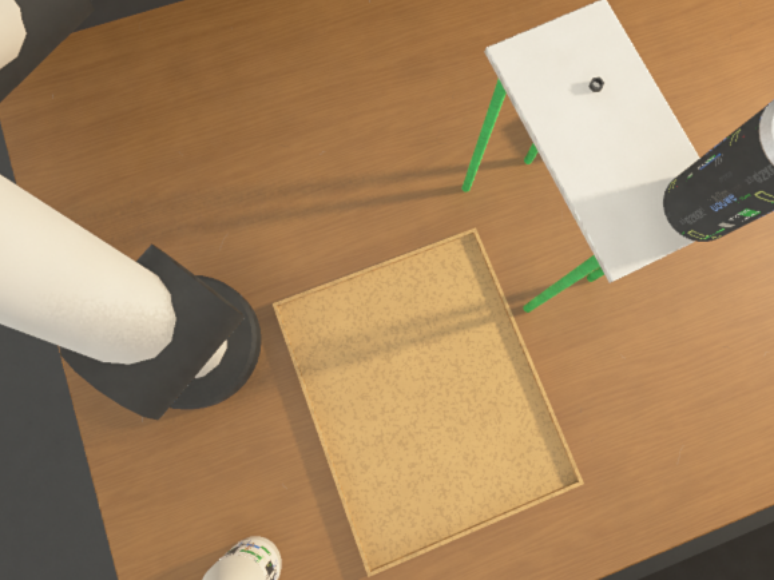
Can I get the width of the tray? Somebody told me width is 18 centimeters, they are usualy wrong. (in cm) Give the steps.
Depth ≈ 71.7 cm
Edge pixels: (321, 440), (528, 353)
Size in pixels = sqrt((528 - 321)^2 + (440 - 353)^2) = 225 px
Focal length ≈ 650 px
True size = depth * size in pixels / focal length = 71.7 * 225 / 650 = 24.8 cm
